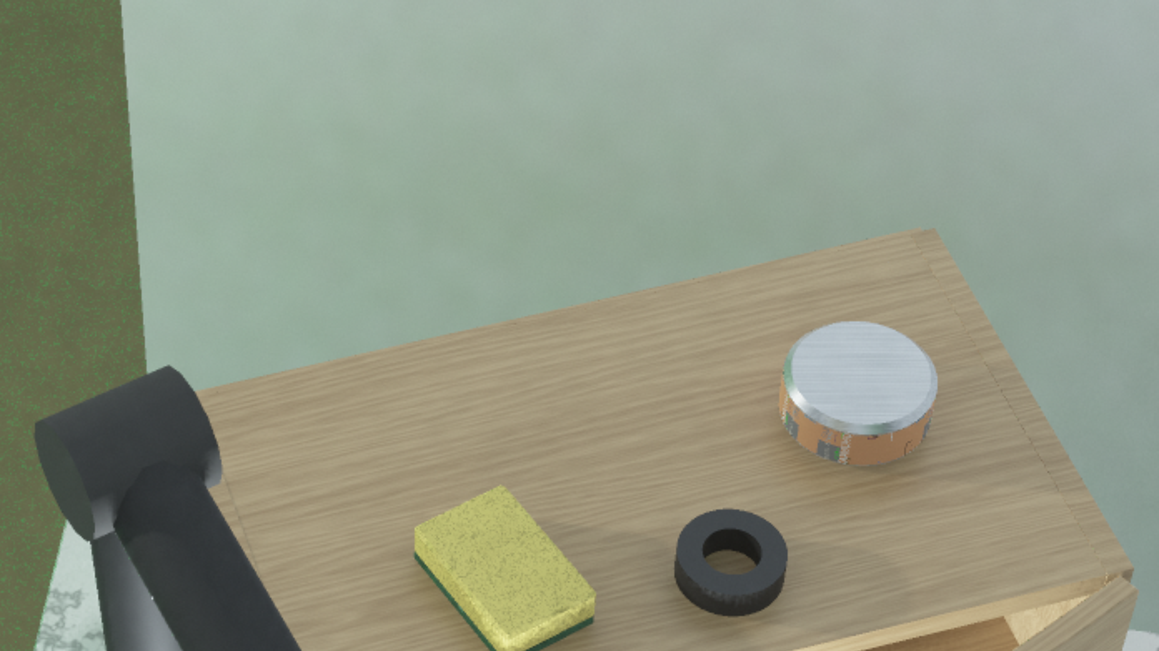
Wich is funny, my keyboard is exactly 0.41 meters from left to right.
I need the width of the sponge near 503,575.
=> I'd put it at 0.06 meters.
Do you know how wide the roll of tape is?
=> My estimate is 0.06 meters.
